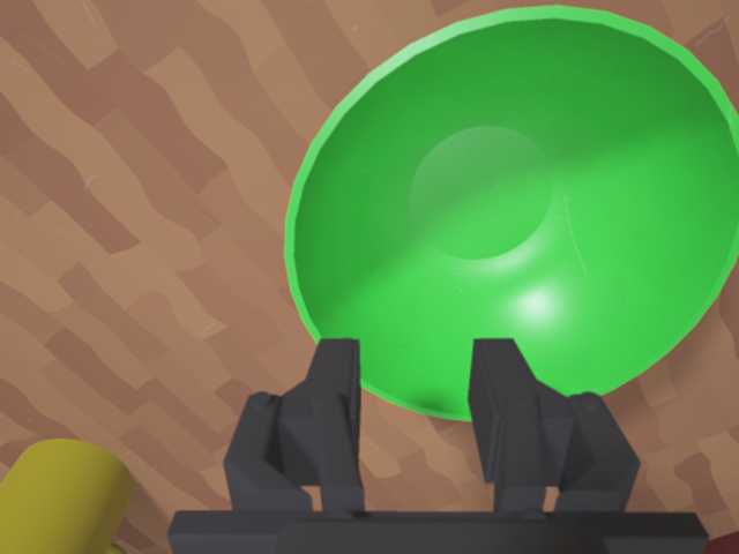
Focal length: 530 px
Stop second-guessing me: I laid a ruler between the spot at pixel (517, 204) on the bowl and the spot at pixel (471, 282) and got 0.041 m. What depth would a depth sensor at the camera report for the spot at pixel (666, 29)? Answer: 0.195 m.
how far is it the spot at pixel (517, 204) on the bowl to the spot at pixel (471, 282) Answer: 0.041 m.
